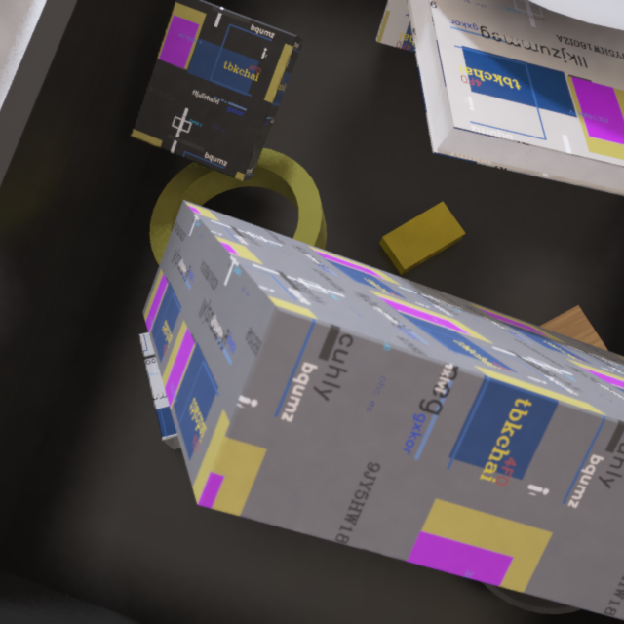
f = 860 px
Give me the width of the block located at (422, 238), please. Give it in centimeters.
2.8 centimetres wide.

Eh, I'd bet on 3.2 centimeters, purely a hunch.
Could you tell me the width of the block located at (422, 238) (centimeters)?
2.8 centimetres wide.

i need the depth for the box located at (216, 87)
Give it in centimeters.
About 48 centimetres.

